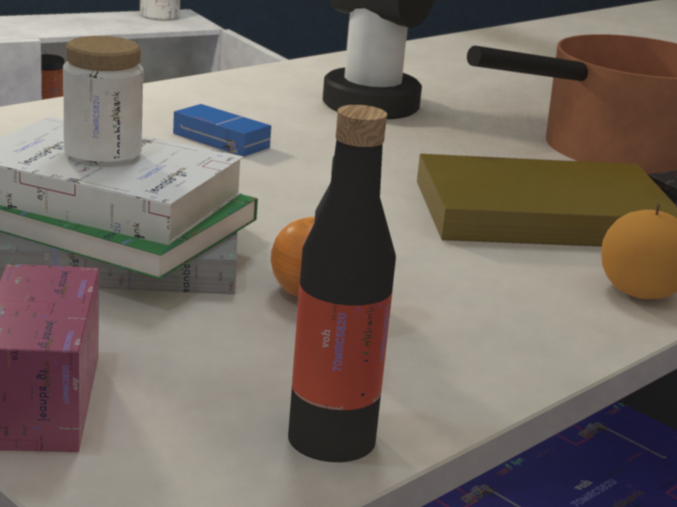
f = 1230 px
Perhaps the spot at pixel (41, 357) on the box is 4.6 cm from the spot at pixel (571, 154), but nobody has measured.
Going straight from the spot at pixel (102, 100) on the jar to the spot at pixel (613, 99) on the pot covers 62.7 cm.
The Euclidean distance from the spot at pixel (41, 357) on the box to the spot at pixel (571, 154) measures 83.2 cm.
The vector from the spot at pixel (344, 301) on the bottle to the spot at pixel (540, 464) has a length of 182.6 cm.
